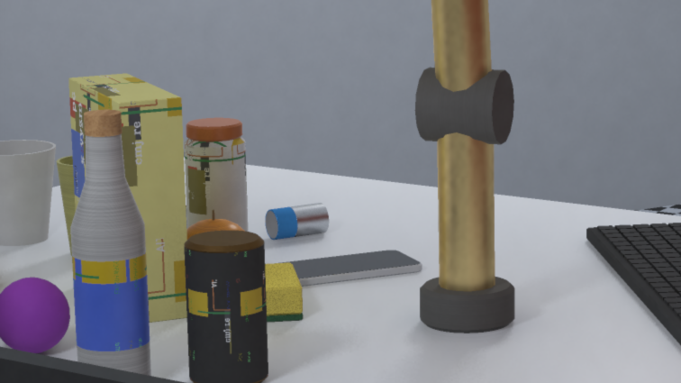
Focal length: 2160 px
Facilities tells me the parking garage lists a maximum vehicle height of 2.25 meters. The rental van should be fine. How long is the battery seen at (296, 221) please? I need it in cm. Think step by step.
Distance ≈ 231.4 cm
Edges: (266, 225), (327, 216)
Apparent size = √((327 - 266)² + (225 - 216)²) = 62 px
Physical size = distance · apparent size / focal length = 231.4 · 62 / 2160 = 6.6 cm
